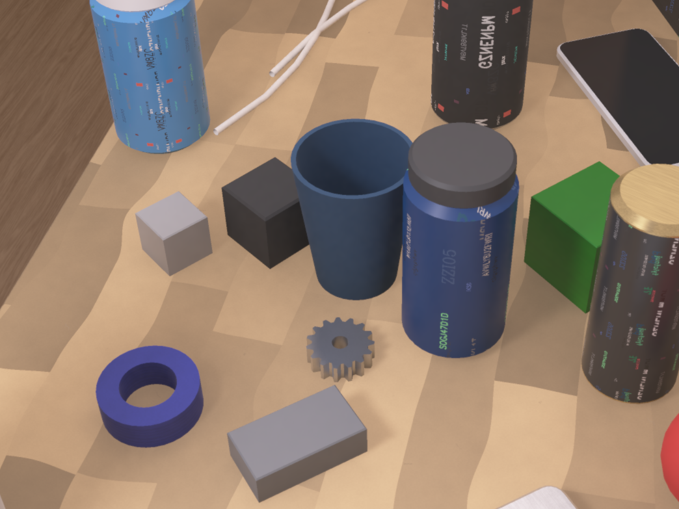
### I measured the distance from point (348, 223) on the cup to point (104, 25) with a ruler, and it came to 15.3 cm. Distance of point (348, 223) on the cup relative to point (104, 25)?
15.3 cm.

